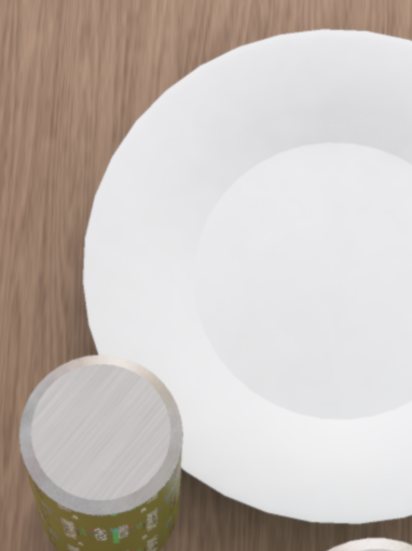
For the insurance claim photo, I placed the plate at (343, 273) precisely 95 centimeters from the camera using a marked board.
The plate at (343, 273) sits 95 centimeters from the camera.
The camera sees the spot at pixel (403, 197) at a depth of 96.1 centimeters.
